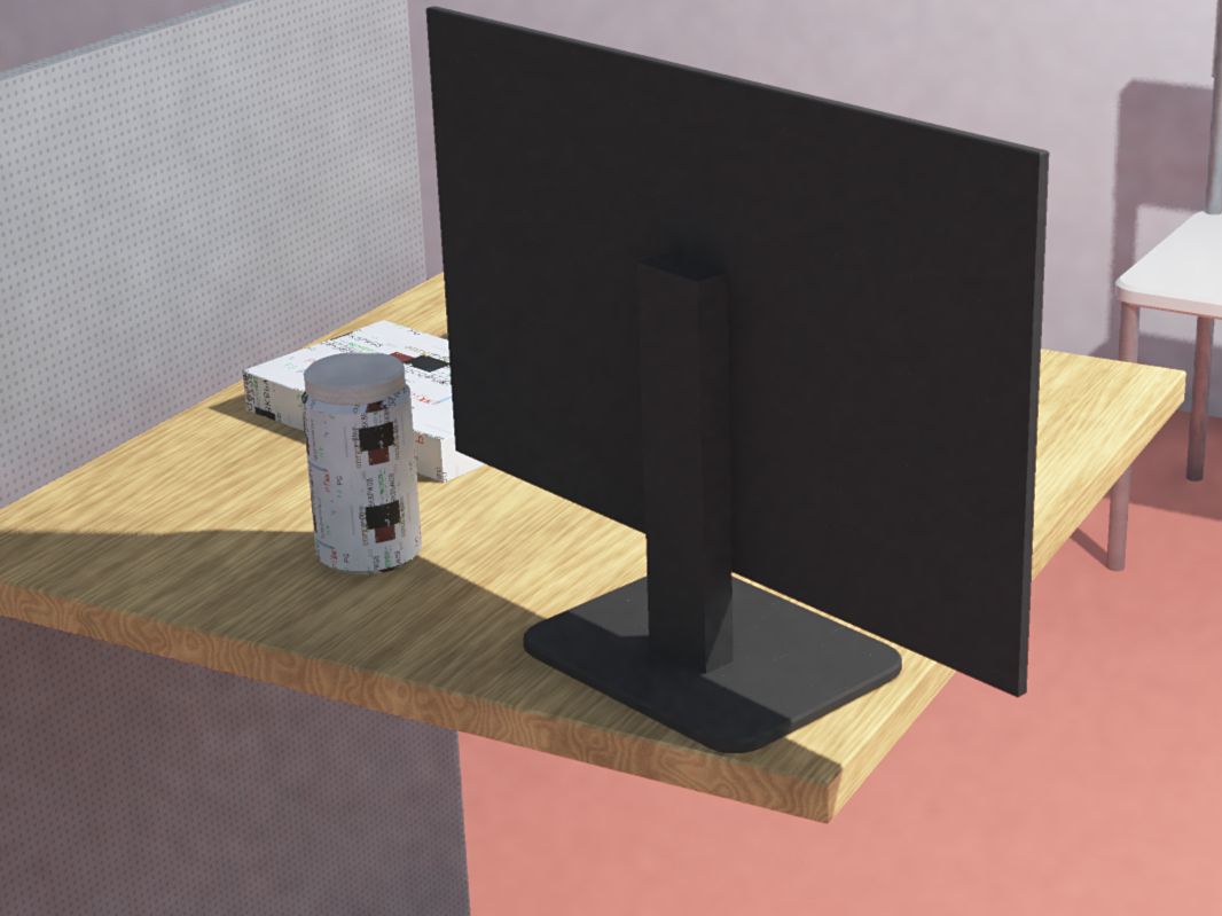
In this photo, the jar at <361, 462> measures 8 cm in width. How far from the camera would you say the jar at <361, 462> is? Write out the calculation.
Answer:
Real size: about 8.0 cm (given)
Edge pixels: (307, 467), (415, 458)
Apparent size = sqrt((415 - 307)^2 + (467 - 458)^2) = 108 px
Focal length: about 2310 px
Depth = focal length * real size / apparent size = 2310 * 8.0 / 108 = 171.1 cm
